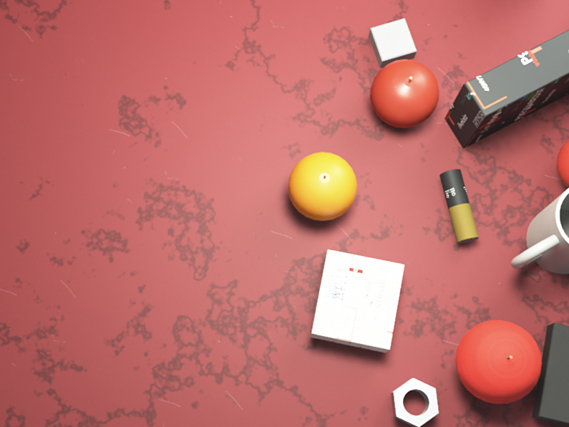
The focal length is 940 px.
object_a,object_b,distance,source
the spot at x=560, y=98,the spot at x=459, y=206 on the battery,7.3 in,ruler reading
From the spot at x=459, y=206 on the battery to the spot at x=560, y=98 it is 7.3 in.
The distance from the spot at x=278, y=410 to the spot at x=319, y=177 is 10 in.
